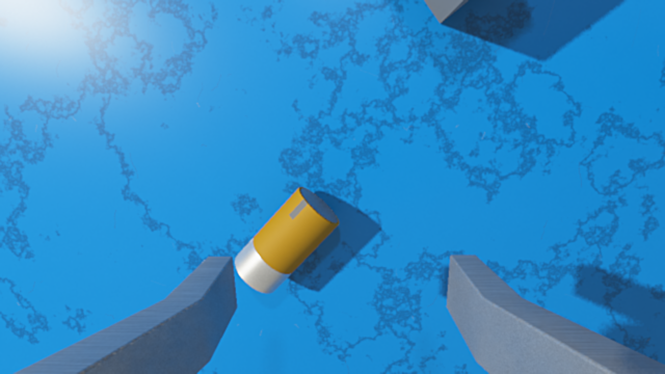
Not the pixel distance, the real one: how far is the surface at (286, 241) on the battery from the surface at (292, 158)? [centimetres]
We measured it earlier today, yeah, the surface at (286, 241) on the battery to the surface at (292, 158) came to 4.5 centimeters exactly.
Between the surface at (286, 241) on the battery and the surface at (292, 158), the distance is 4.5 centimeters.
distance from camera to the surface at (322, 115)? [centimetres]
The surface at (322, 115) sits 16.8 centimeters from the camera.
